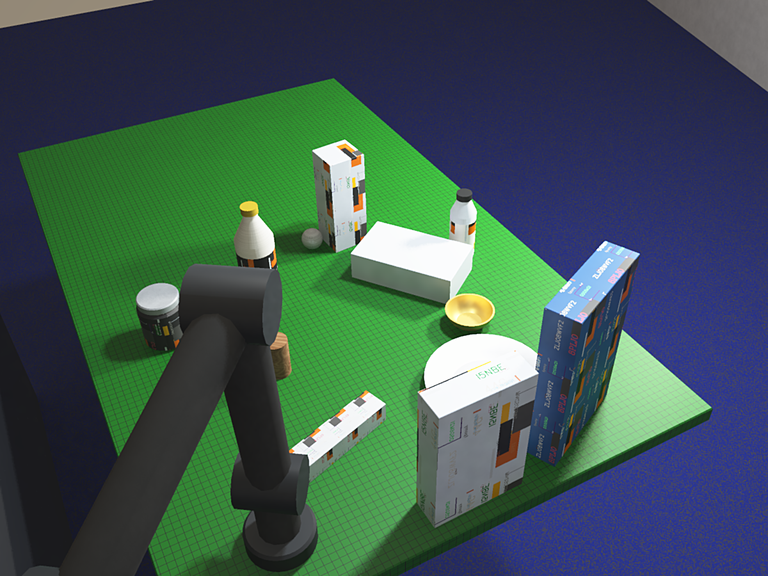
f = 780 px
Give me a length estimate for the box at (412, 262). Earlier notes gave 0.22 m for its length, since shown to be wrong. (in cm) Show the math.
Depth ≈ 149.0 cm
Edges: (357, 245), (466, 277)
Apparent span = √((466 − 357)² + (277 − 245)²) = 114 px
Physical span = depth × apparent span / focal length = 149.0 × 114 / 780 = 21.8 cm
